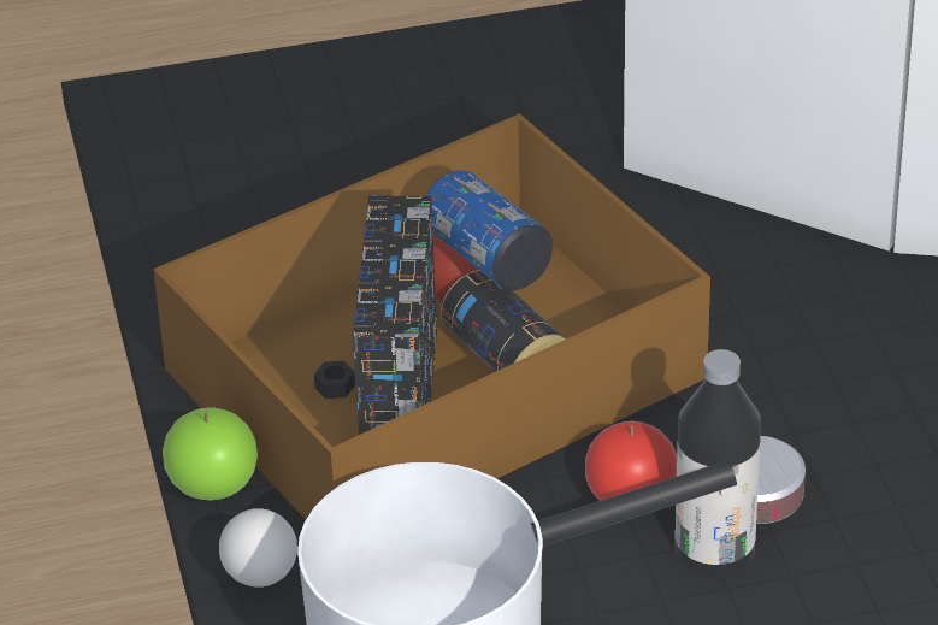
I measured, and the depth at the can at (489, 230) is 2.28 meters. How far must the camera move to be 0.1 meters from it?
2.18 meters.
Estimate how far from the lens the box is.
2.2 meters.
